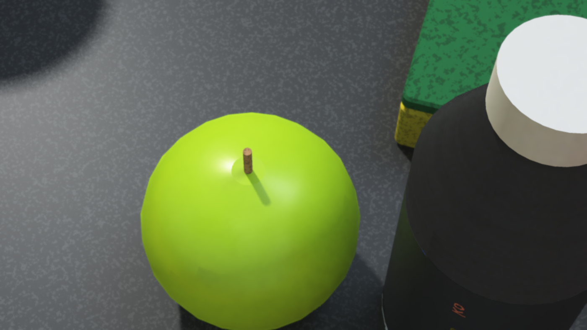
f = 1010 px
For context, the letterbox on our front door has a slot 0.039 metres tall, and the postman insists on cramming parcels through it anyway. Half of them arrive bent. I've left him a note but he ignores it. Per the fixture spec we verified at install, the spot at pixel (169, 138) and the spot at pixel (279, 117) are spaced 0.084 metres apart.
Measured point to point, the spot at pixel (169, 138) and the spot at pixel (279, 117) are 0.084 metres apart.
